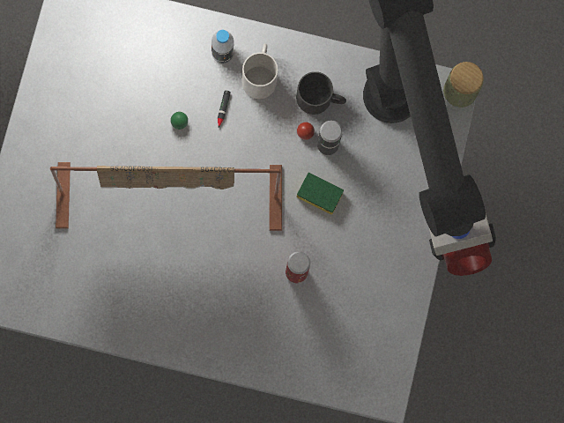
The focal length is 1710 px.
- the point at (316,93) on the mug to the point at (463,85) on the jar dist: 36 centimetres
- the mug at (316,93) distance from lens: 414 centimetres
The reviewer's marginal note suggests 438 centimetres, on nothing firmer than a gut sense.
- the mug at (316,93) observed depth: 414 centimetres
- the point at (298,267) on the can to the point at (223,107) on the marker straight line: 46 centimetres
